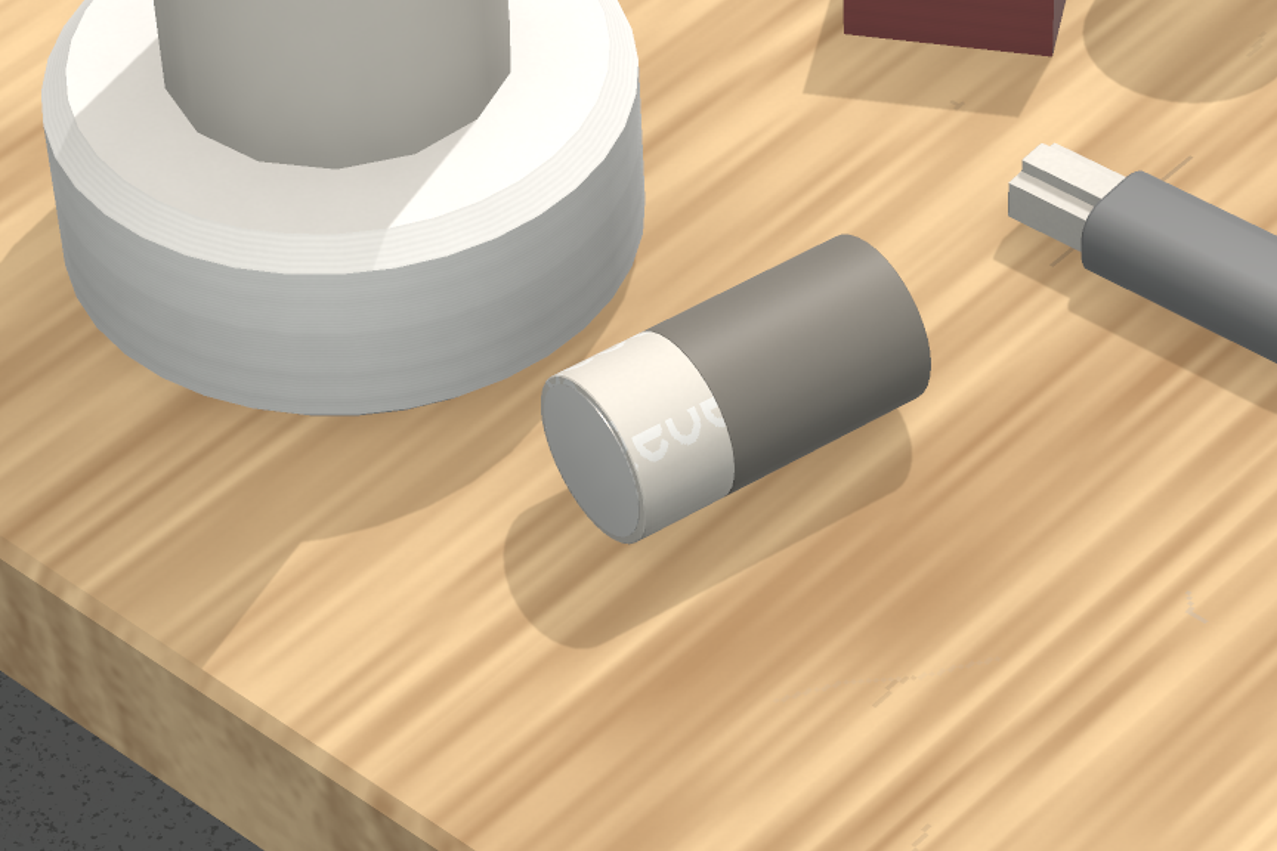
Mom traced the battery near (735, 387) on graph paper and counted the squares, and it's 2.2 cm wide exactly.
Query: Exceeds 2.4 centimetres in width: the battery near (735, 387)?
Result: No.
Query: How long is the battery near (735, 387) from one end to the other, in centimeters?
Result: It's 4.8 centimetres long.
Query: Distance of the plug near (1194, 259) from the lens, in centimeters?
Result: 62.9 centimetres from the camera.
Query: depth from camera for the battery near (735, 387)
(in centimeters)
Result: The camera is 59.8 centimetres from the battery near (735, 387).
